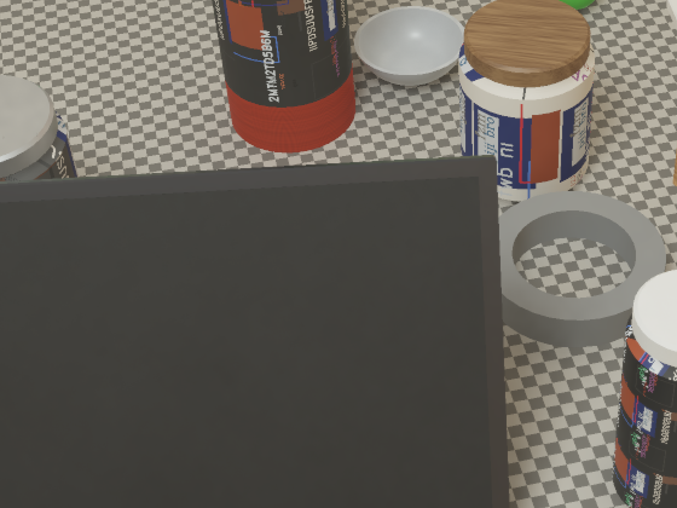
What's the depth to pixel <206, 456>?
778mm.
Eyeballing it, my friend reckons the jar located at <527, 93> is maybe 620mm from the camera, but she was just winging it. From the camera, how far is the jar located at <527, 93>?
931mm.
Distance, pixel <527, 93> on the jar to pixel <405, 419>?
257mm.
